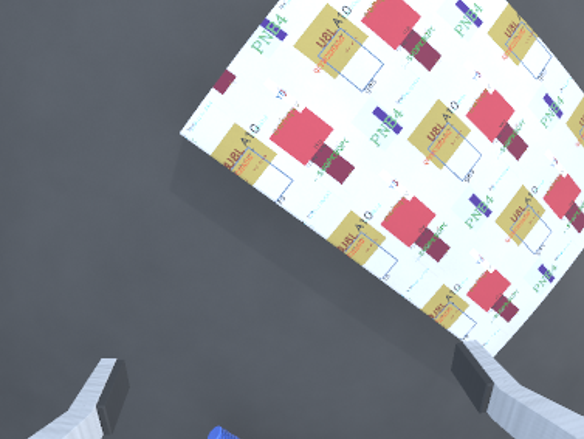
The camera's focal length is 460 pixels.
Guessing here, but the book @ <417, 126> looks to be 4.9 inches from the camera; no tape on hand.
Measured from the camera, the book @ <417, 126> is 7.1 inches away.
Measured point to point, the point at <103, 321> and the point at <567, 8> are 11.4 inches apart.
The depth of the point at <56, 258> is 8 inches.
